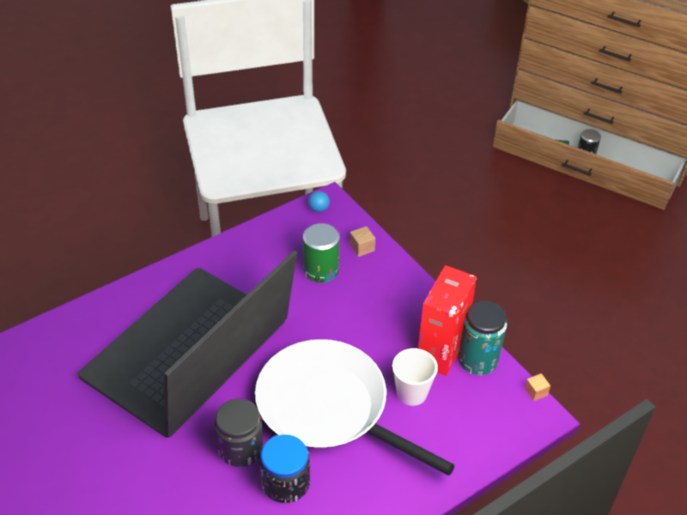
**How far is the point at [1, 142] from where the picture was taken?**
12.1 ft

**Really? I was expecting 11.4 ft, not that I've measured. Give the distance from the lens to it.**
12.1 ft

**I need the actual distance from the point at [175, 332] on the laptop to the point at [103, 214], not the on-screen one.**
5.3 ft

